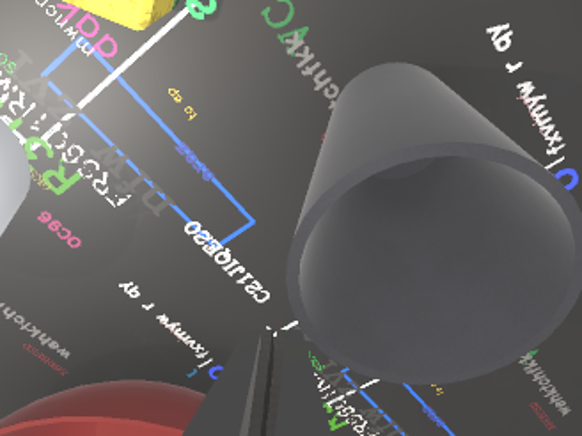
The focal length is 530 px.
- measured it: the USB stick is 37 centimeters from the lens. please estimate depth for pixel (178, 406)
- About 22.9 centimeters
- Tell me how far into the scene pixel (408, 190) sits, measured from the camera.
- About 20.4 centimeters
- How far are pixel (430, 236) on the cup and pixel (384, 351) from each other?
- About 5.3 centimeters
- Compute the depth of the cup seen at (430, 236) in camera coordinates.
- About 17.8 centimeters
